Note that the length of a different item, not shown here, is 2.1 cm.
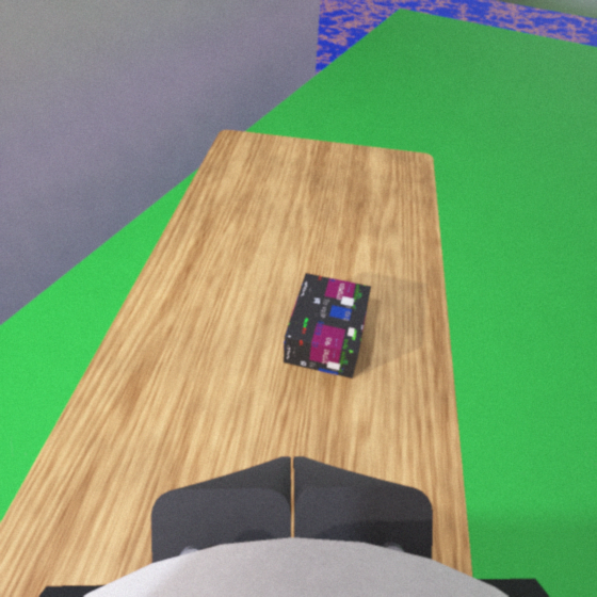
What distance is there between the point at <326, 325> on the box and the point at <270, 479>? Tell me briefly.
30.3 cm
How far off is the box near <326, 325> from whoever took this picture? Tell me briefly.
Looks like 39.1 cm.
